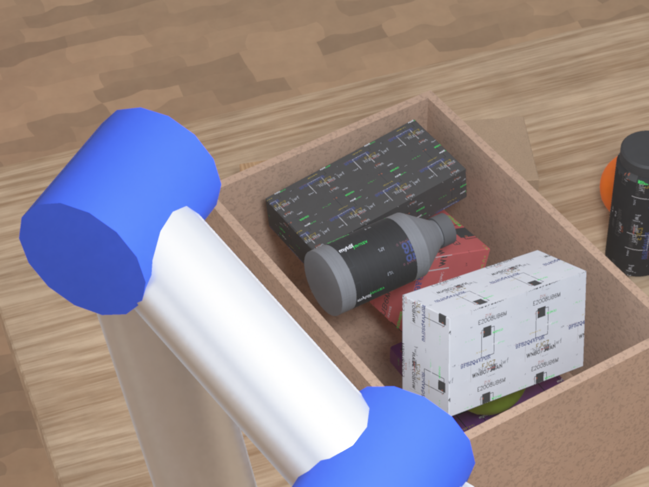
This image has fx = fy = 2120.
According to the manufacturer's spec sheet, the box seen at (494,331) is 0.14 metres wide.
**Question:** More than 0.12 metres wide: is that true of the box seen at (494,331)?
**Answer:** Yes.

